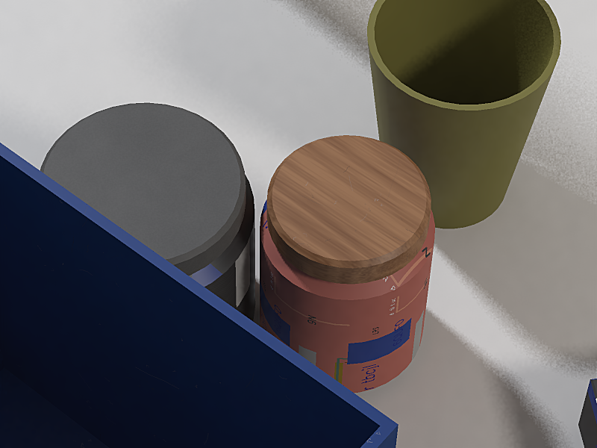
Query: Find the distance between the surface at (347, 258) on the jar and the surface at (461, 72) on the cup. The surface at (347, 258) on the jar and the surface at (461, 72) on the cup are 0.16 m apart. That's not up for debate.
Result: 0.16 m
